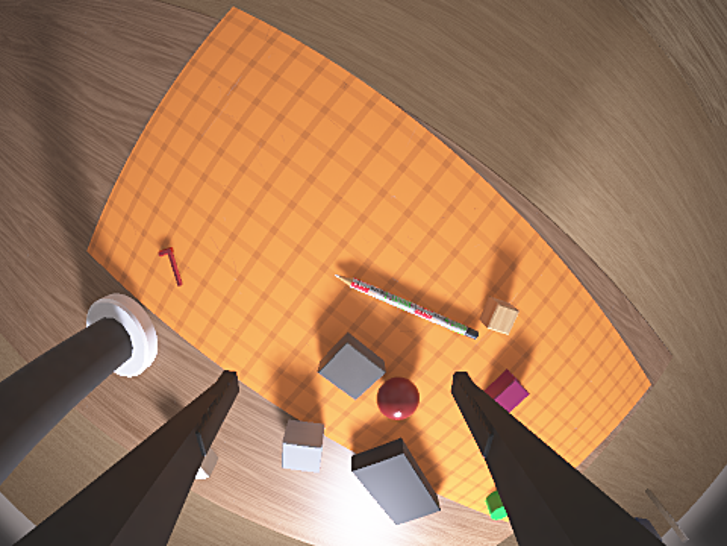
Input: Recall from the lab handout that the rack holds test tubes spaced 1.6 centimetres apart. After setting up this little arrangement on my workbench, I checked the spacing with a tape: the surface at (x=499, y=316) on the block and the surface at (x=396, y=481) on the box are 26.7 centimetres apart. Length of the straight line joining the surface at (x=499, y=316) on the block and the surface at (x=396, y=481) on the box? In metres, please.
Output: 0.267 m
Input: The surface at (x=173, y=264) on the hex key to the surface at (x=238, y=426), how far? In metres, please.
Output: 0.243 m
